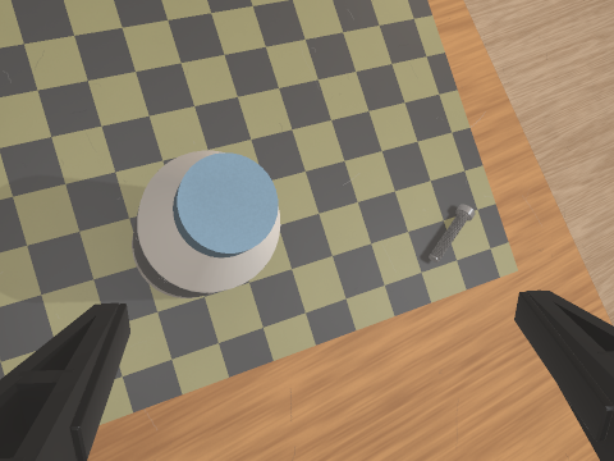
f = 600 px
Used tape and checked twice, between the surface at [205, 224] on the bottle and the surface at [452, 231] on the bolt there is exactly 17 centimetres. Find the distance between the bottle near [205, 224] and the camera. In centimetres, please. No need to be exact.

It's 17 centimetres away.

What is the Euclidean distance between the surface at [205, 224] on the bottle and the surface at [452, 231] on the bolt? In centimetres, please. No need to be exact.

I get 17 centimetres.

